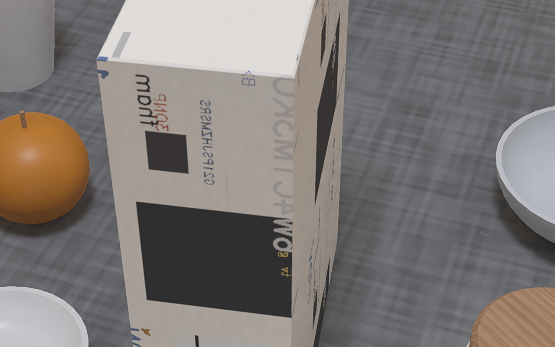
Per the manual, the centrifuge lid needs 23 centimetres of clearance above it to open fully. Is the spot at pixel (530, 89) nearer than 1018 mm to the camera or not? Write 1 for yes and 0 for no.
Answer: 1
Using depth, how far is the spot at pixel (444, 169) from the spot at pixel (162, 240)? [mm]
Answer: 298 mm
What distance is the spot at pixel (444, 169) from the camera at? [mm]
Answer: 657 mm
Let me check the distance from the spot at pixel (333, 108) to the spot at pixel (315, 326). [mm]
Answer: 104 mm
